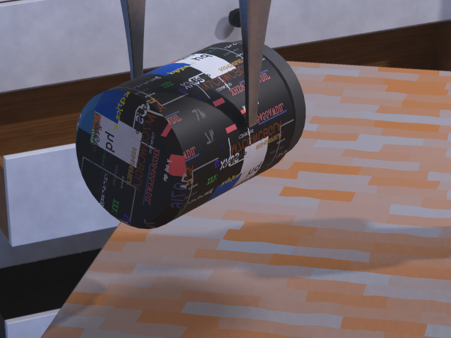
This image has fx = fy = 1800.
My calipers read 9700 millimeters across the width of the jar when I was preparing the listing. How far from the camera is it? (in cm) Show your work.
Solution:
9700 millimeters can't be right, so I'll go by the picture.
Real span ~ 8.5 cm
Edge pixels: (159, 67), (222, 193)
Apparent span = sqrt((222 - 159)**2 + (193 - 67)**2) = 141 px
Depth = focal length * real span / apparent span = 1800 * 8.5 / 141 = 108.5 cm
